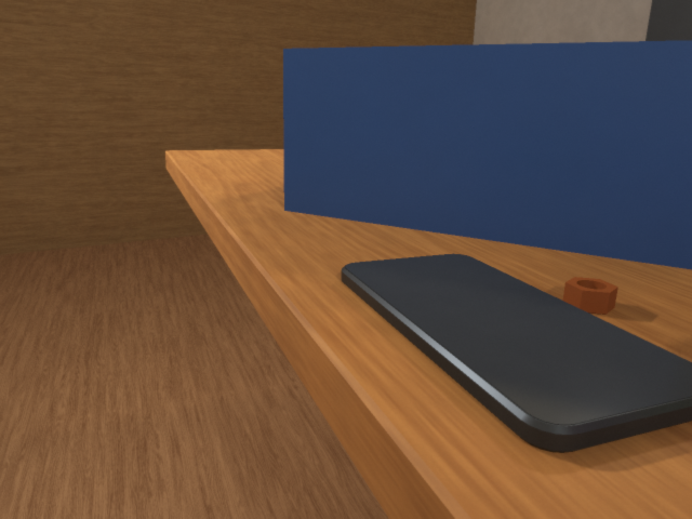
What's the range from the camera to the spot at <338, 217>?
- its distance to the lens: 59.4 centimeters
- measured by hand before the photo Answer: 59.4 centimeters
